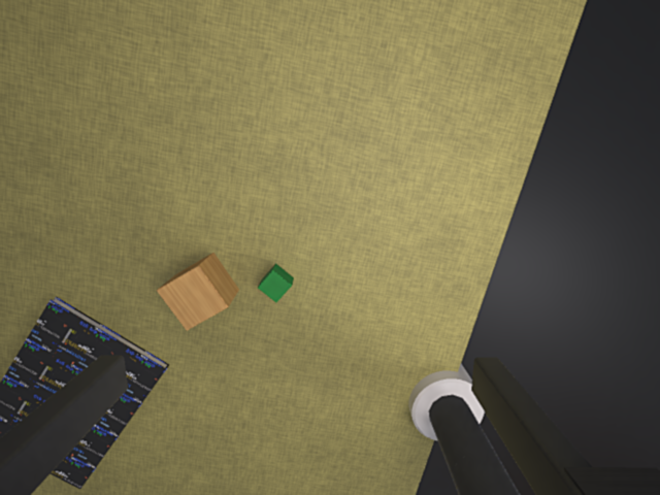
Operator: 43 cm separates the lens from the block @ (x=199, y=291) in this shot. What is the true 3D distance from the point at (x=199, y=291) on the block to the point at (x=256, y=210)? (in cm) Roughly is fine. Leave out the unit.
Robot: 12
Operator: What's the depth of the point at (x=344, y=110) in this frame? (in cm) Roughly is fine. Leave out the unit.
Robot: 44
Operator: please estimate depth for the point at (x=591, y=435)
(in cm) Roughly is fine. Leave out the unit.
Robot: 163
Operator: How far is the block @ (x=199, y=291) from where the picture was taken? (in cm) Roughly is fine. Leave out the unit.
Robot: 43
